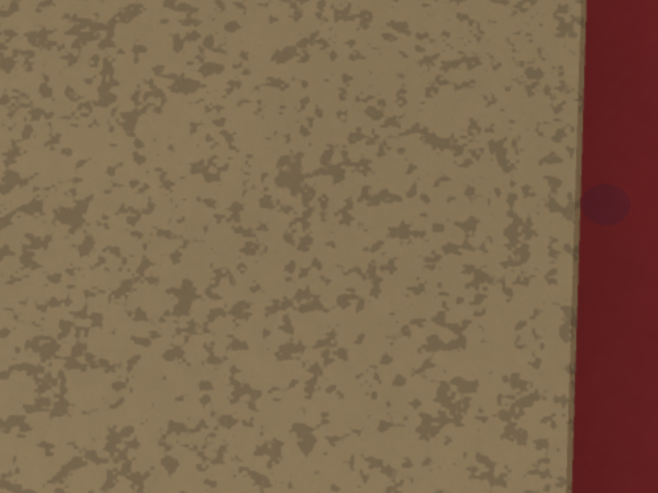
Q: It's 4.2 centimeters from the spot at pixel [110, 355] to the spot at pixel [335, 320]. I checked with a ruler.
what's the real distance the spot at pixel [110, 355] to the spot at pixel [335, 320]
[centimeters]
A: 4.2
